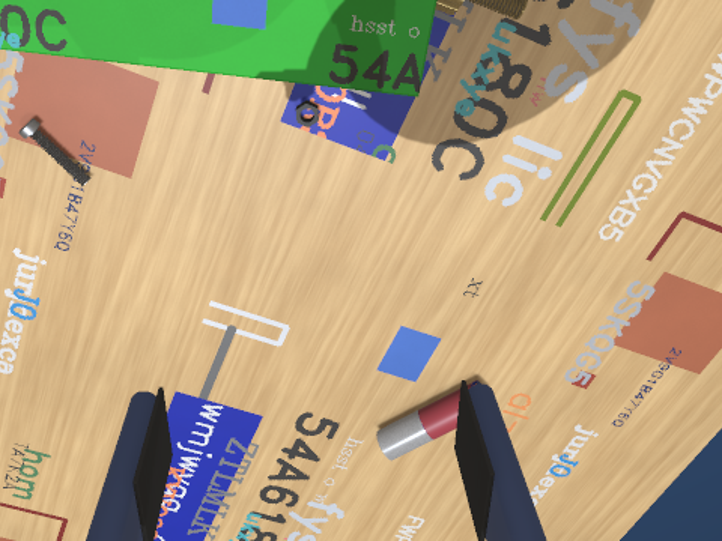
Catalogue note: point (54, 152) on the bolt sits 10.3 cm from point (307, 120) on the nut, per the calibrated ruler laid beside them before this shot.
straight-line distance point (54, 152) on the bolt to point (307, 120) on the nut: 10.3 cm
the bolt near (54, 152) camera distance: 29.1 cm
